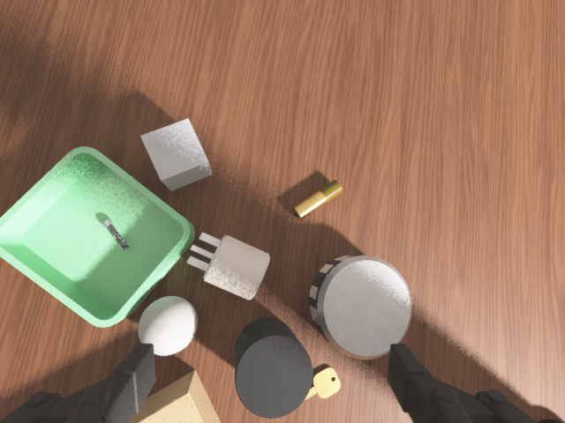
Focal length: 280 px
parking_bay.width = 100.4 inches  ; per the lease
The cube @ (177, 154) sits 8.8 inches from the camera.
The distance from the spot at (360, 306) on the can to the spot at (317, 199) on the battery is 3.9 inches.
